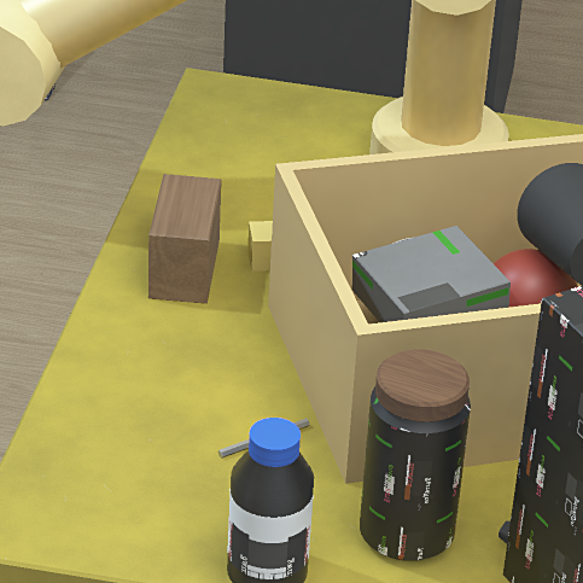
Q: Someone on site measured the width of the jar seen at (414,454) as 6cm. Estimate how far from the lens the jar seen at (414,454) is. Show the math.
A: Physical size: about 6.0 cm (from the question)
Edges: (366, 449), (462, 461)
Size in the image = sqrt((462 - 366)^2 + (461 - 449)^2) = 97 px
Focal length: about 2230 px
Distance from the camera = focal length * physical size / size in the image = 2230 * 6.0 / 97 = 137.9 cm
